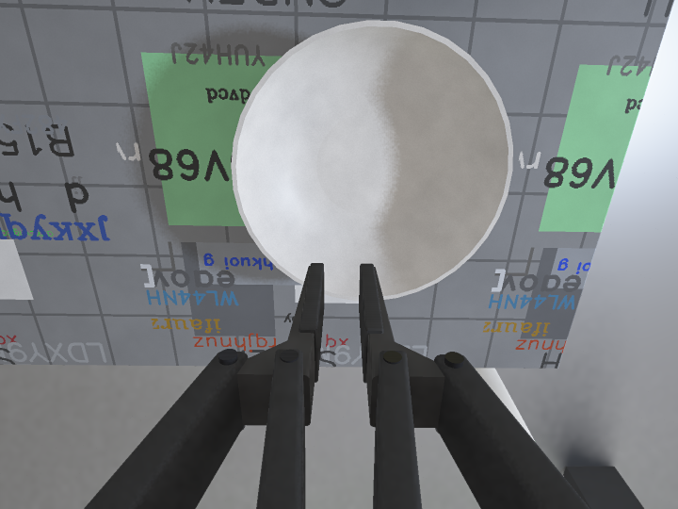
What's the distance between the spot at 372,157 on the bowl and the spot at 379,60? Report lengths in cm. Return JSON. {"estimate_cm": 6.5}
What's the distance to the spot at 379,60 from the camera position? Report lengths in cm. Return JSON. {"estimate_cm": 25.4}
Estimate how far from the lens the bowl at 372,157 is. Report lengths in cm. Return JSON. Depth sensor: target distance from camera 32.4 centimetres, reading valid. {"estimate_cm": 32.4}
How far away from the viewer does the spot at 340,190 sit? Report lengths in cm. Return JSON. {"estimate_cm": 33.5}
